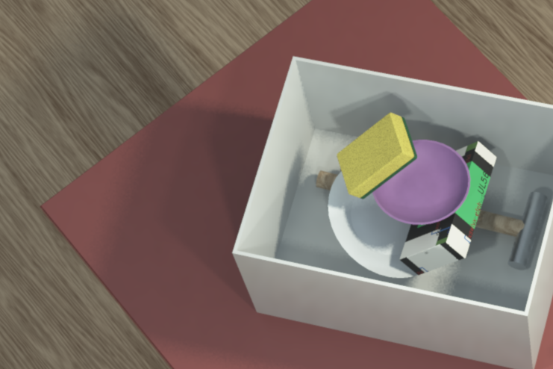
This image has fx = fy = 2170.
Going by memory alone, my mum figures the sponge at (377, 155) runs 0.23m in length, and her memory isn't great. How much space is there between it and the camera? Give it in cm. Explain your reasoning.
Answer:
Actual size ≈ 11.3 cm
Opposite edges: (344, 180), (408, 131)
Size in pixels = √((408 − 344)² + (180 − 131)²) = 81 px
Distance from the camera = focal length × actual size / size in pixels = 2170 × 11.3 / 81 = 302.7 cm
